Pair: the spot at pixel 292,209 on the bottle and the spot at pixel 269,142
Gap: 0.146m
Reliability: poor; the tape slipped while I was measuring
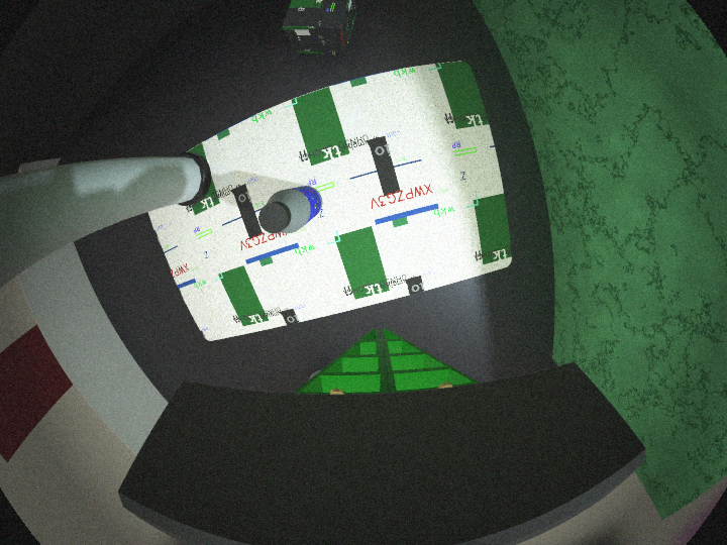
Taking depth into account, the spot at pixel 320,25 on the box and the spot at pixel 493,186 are 0.335m apart.
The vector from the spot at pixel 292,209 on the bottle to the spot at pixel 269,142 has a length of 0.171m.
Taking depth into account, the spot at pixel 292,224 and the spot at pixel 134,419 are 0.712m apart.
